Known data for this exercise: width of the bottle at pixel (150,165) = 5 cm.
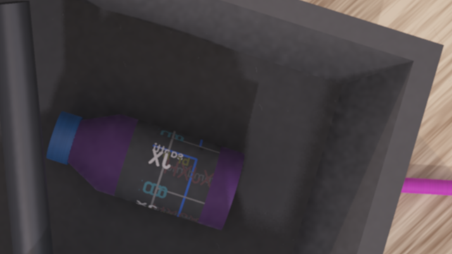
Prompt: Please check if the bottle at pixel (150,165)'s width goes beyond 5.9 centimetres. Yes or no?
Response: No.

